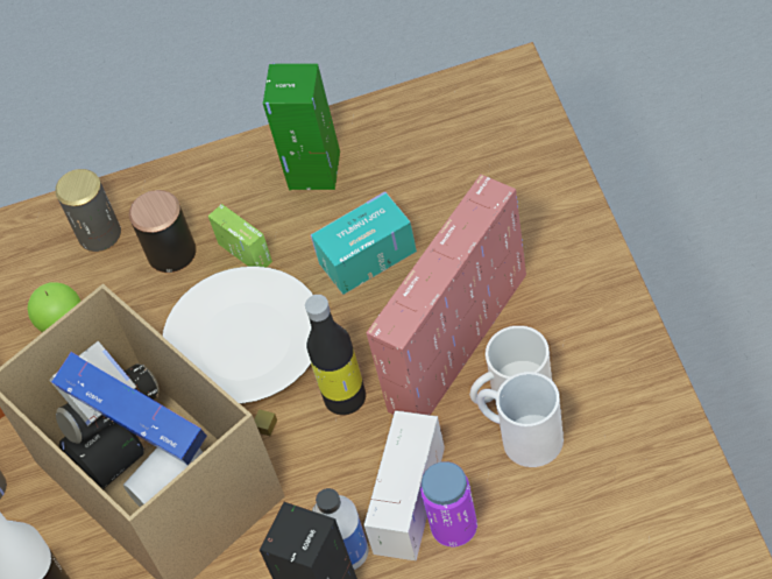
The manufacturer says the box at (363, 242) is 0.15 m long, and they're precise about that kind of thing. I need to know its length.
0.15 m
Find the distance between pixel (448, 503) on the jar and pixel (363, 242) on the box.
0.5 m
